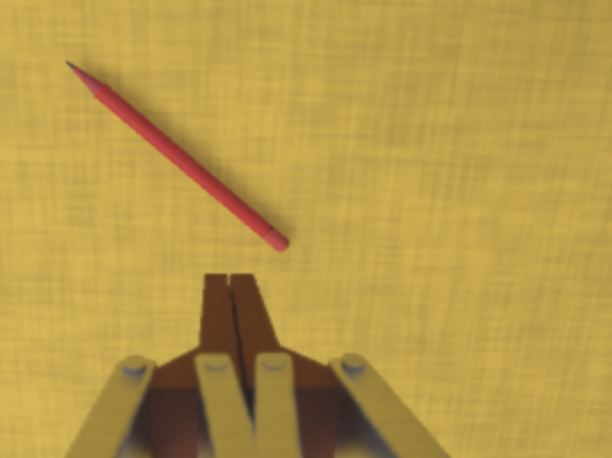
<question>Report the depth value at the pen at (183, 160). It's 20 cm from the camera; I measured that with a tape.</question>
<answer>20 cm.</answer>
